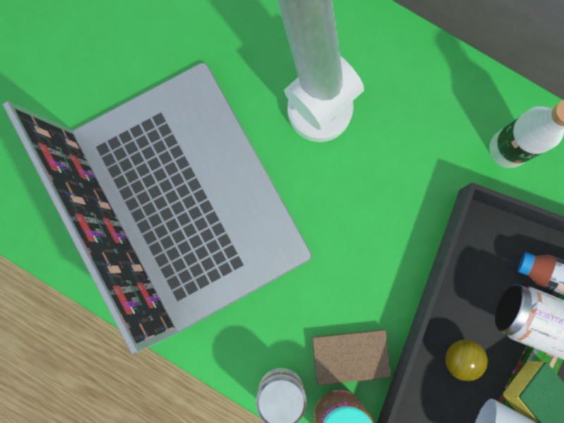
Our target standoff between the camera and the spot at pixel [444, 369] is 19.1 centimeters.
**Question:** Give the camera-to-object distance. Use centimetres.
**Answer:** About 106.7cm from the camera.

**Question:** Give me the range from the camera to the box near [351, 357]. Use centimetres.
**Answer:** 104.7cm or so.

